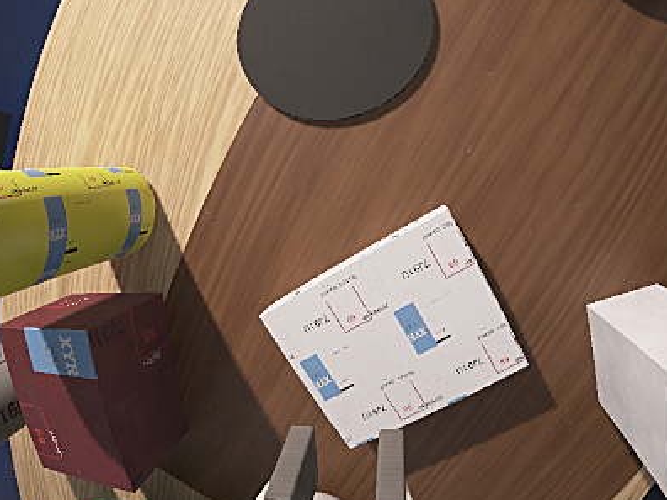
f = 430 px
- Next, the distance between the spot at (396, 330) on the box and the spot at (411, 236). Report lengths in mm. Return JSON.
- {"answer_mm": 45}
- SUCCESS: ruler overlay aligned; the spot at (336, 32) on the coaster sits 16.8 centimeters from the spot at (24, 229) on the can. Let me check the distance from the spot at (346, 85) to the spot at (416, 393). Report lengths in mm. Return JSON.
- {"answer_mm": 156}
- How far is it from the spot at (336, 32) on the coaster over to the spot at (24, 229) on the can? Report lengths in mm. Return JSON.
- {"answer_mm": 168}
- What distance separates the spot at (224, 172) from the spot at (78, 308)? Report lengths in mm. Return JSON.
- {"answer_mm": 115}
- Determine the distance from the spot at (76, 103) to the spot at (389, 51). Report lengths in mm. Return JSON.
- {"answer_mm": 202}
